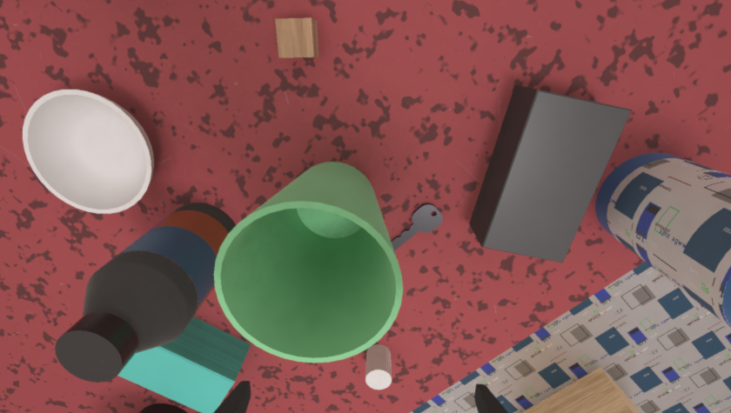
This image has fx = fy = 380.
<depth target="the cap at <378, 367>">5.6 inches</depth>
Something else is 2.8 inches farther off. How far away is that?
8.4 inches
